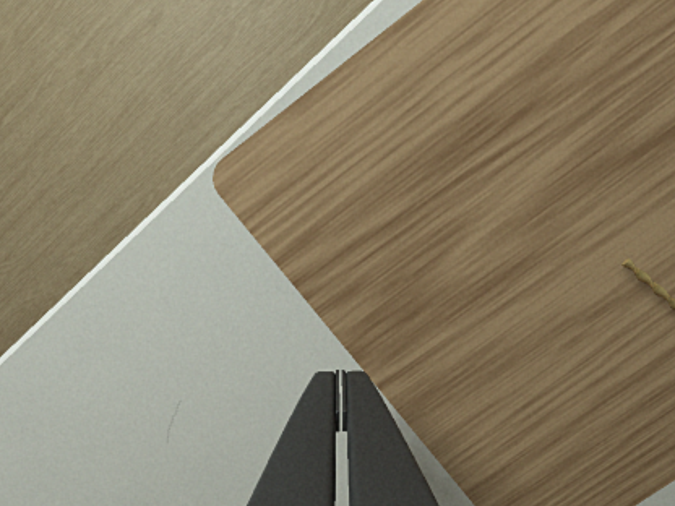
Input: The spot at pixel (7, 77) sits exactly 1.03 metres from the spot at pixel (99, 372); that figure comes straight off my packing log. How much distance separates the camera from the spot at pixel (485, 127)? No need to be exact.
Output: 0.17 metres
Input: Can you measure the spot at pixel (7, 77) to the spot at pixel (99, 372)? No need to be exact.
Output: 1.03 metres
